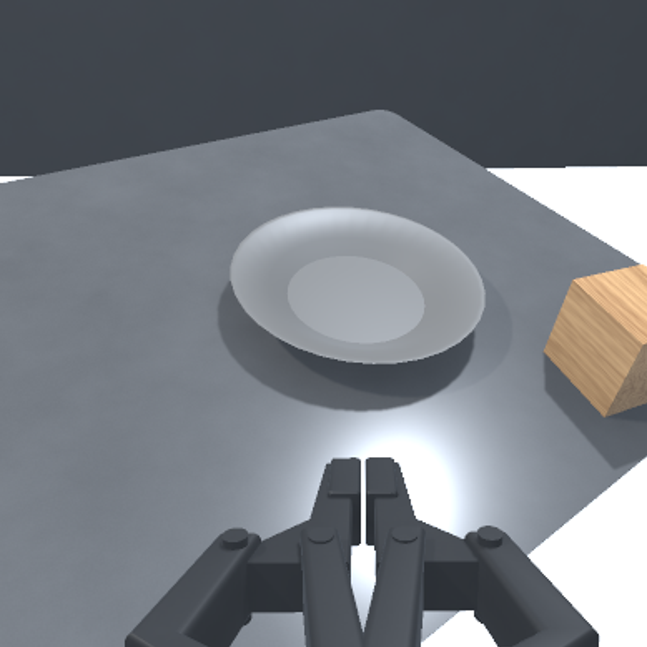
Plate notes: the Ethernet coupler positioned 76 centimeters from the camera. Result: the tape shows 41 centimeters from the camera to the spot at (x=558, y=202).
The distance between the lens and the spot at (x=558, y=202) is 41 centimeters.
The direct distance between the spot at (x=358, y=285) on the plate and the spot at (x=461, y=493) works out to 12 centimeters.
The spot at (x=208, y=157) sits 41 centimeters from the camera.
